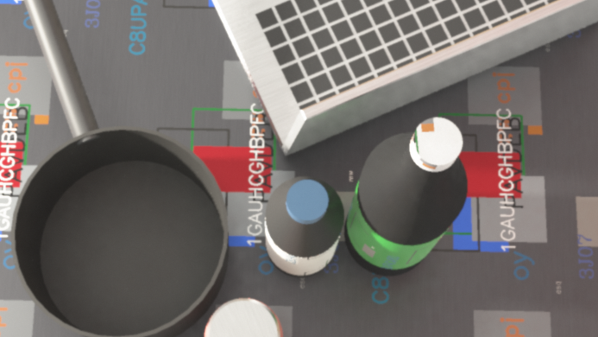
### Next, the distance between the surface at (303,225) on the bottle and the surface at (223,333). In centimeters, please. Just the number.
11

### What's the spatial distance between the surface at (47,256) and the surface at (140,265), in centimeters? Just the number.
8

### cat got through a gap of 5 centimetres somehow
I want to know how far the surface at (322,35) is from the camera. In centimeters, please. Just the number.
102

